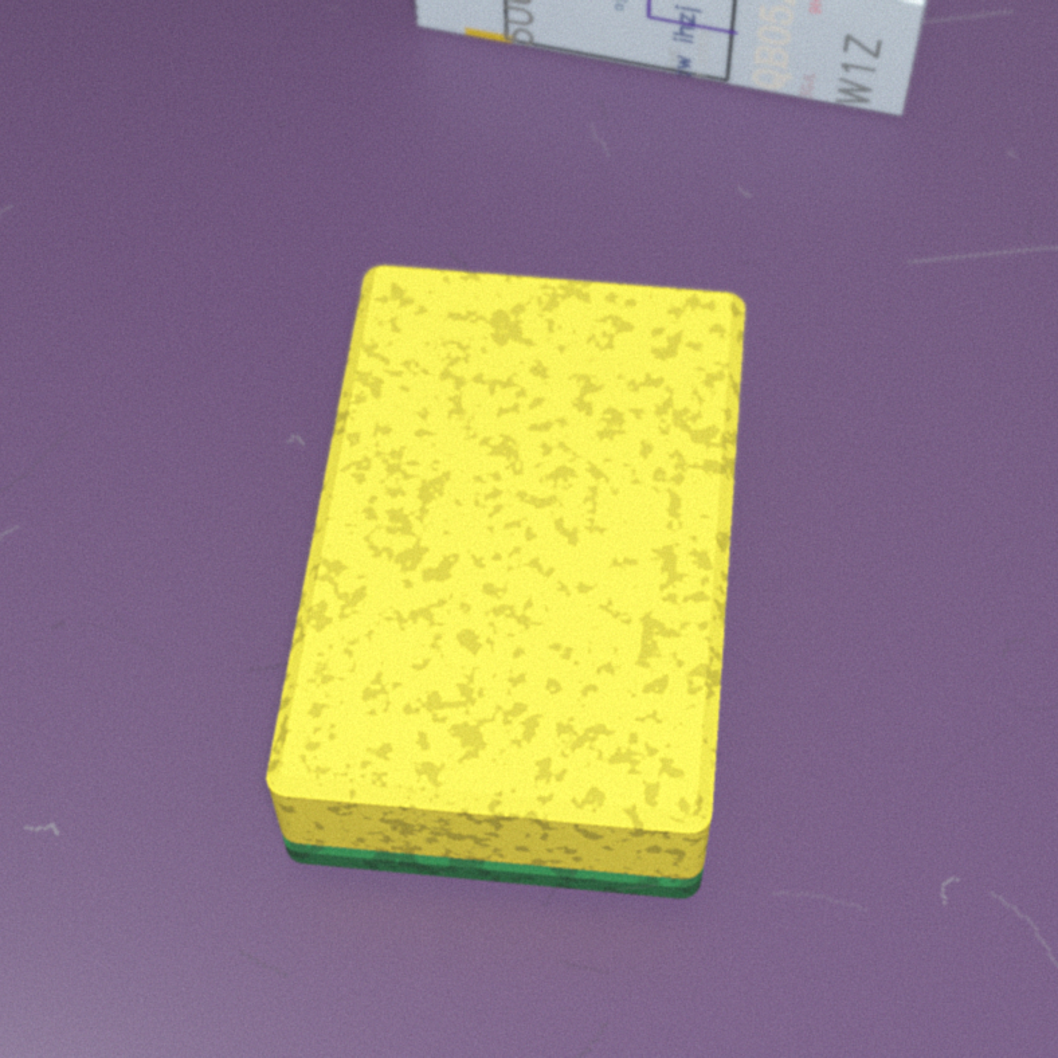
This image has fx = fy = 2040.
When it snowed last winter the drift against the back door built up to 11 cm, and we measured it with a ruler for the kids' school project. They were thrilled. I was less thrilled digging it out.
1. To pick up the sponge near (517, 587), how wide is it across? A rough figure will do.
6 cm.
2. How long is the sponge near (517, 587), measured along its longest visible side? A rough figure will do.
9 cm.
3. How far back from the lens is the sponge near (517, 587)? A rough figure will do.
28 cm.
